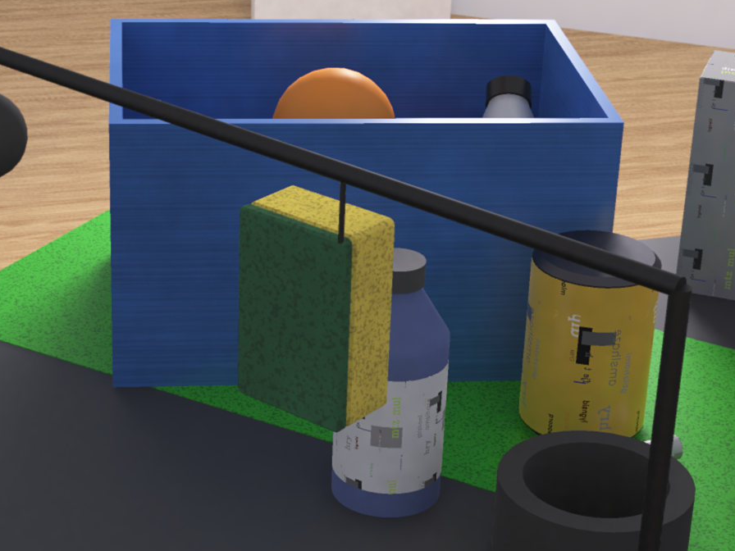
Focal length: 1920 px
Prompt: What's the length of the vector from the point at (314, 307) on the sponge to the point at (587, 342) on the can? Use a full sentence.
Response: Between the point at (314, 307) on the sponge and the point at (587, 342) on the can, the distance is 0.329 m.

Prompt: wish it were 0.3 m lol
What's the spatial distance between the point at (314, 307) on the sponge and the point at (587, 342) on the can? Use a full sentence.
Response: The direct distance between the point at (314, 307) on the sponge and the point at (587, 342) on the can works out to 0.329 m.

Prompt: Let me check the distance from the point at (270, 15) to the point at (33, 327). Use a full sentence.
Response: The segment joining the point at (270, 15) and the point at (33, 327) has a length of 3.14 m.

